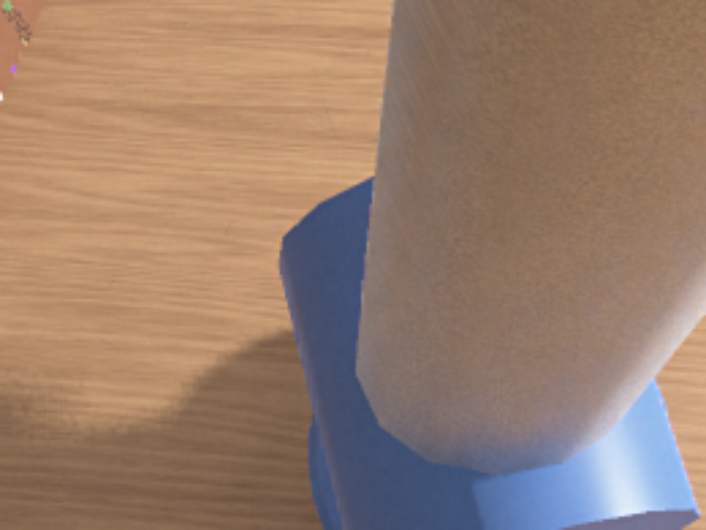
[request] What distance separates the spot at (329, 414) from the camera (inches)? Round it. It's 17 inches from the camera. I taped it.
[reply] 17 inches
